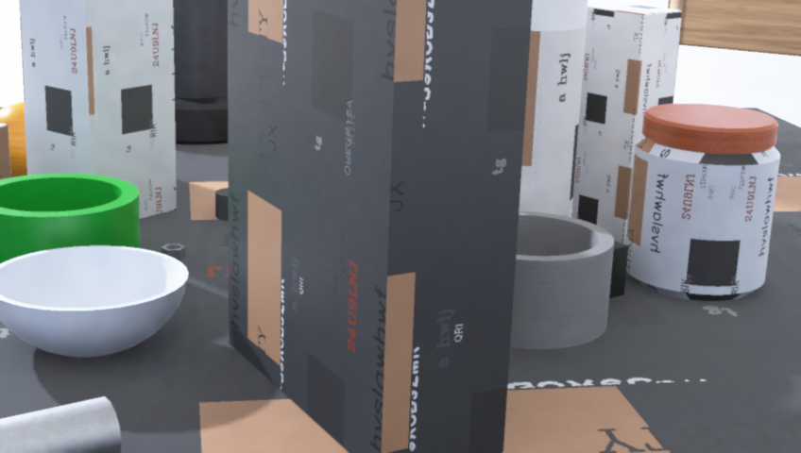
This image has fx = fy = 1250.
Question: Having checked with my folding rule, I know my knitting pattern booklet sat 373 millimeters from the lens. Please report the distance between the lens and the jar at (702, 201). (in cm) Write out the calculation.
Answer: True size ≈ 11.9 cm
Opposite edges: (694, 300), (711, 104)
Apparent size = √((711 − 694)² + (300 − 104)²) = 197 px
Distance = focal length × true size / apparent size = 1250 × 11.9 / 197 = 75.5 cm
